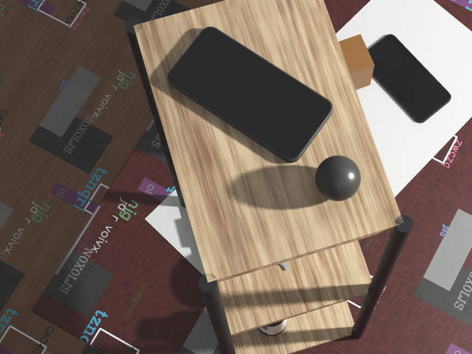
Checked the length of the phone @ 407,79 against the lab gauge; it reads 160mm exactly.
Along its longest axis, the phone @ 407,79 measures 160mm.
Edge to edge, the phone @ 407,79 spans 77mm.
